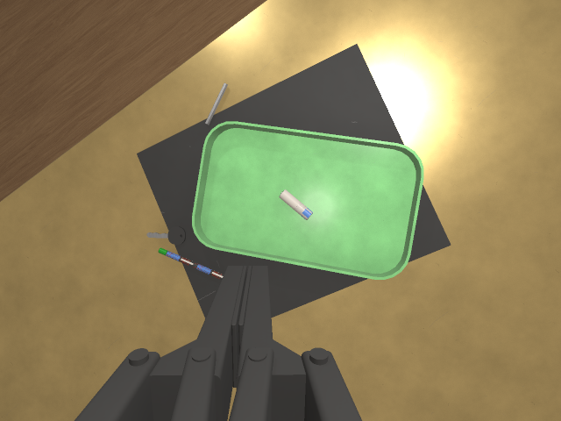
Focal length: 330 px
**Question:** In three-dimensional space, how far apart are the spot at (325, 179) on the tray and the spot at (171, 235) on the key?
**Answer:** I'd say 23.9 cm.

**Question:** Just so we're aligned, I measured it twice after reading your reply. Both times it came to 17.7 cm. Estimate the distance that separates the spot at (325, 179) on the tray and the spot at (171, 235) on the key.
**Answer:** Using the given value, 17.7 cm.

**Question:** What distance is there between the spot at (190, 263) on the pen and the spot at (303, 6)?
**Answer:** It comes to 29.6 cm.

